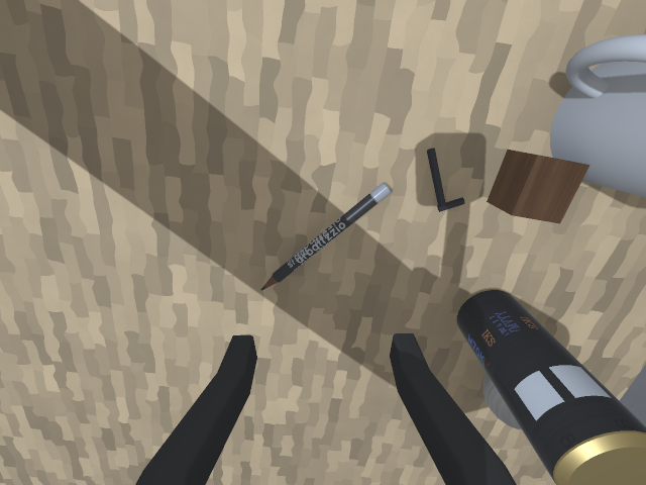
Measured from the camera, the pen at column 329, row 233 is 23 centimetres away.
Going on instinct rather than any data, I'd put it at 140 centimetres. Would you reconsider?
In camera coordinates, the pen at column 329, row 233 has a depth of 23 centimetres.
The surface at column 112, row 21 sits 19 centimetres from the camera.
